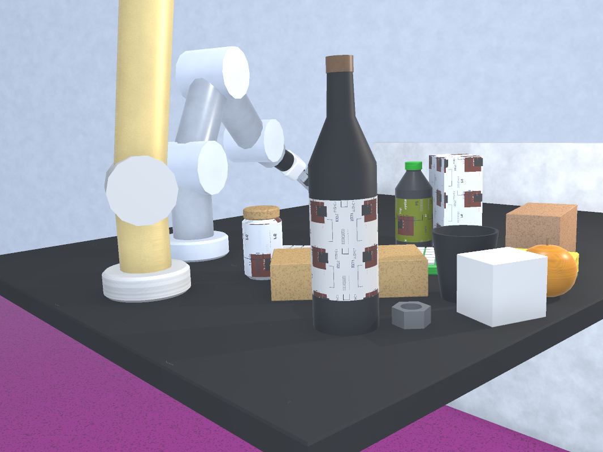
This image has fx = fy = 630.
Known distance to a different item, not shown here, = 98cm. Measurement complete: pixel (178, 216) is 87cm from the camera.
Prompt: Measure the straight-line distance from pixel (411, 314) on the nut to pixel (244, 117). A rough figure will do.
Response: 54cm.

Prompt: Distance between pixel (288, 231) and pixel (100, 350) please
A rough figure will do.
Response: 52cm.

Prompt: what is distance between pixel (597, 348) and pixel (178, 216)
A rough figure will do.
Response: 82cm.

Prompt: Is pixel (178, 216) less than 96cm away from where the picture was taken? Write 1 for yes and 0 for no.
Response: 1

